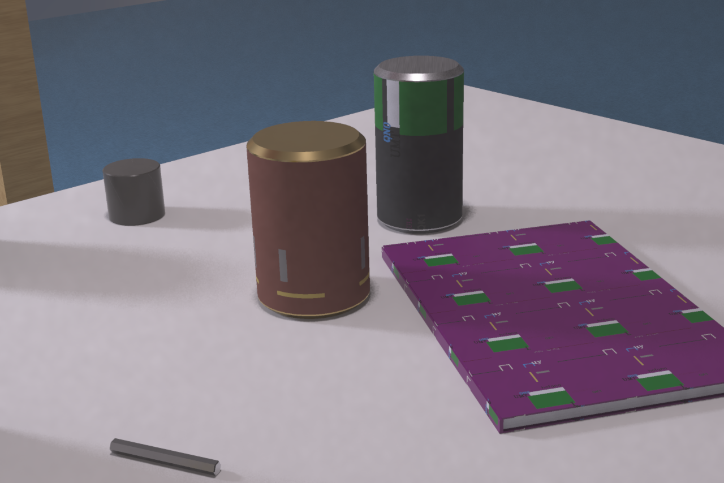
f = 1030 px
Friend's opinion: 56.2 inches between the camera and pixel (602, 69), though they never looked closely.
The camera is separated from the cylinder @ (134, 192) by 31.2 inches.
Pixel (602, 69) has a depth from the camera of 150.1 inches.
